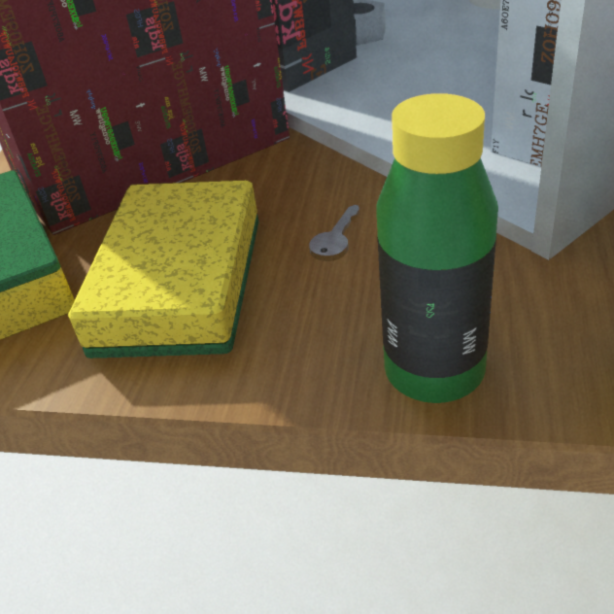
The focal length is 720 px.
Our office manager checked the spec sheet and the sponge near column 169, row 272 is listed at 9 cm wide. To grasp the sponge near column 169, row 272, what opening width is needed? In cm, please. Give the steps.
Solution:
Actual span ≈ 9.0 cm (your figure)
Answer: 9.0 cm
